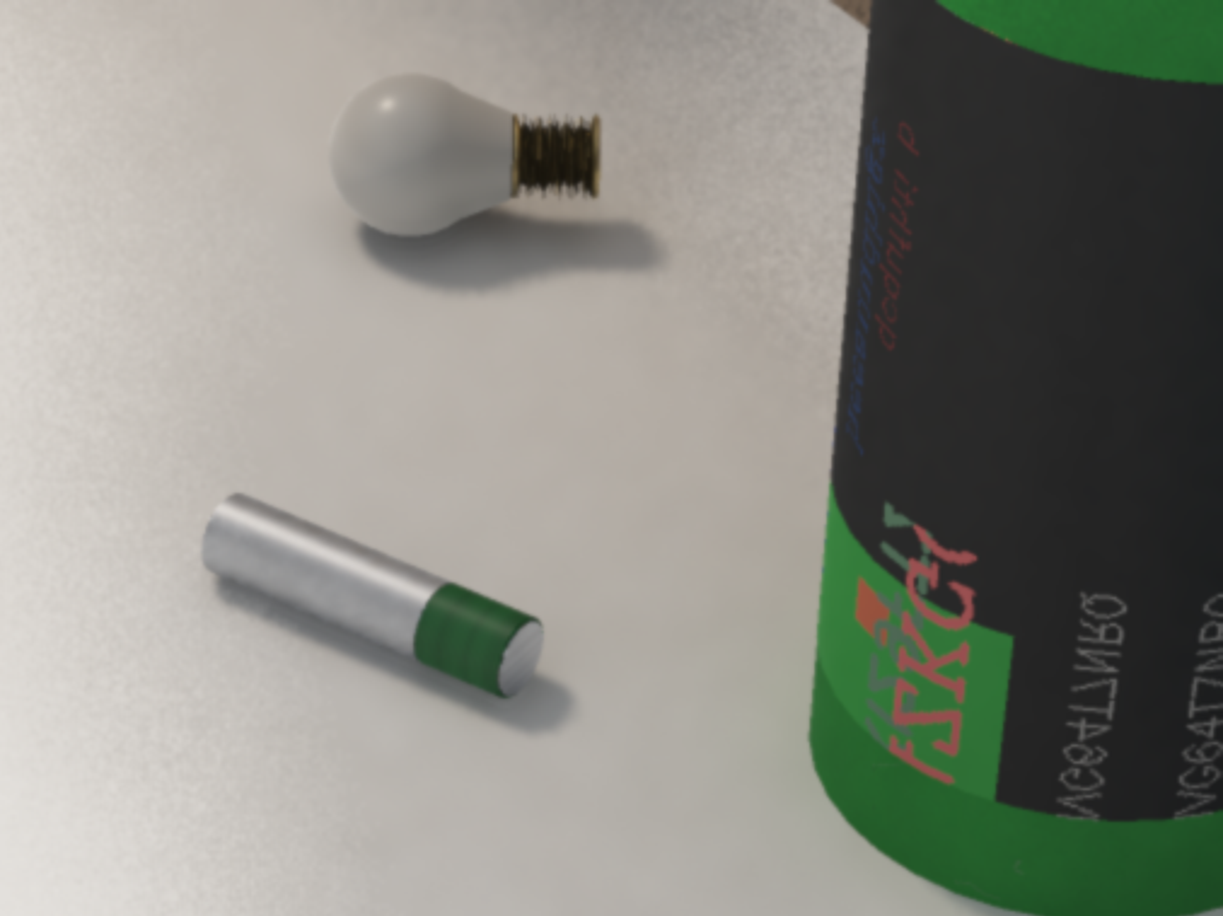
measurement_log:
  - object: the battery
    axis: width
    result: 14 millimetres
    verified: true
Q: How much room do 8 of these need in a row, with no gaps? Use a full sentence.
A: It works out to 112 millimetres.
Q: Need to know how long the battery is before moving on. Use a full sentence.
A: The span of the battery along its longest direction is 61 millimetres.
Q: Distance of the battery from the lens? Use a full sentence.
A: Measured from the camera, the battery is 807 millimetres away.
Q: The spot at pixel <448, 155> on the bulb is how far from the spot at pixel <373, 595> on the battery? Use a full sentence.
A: A string stretched from the spot at pixel <373, 595> on the battery to the spot at pixel <448, 155> on the bulb would measure 123 millimetres.
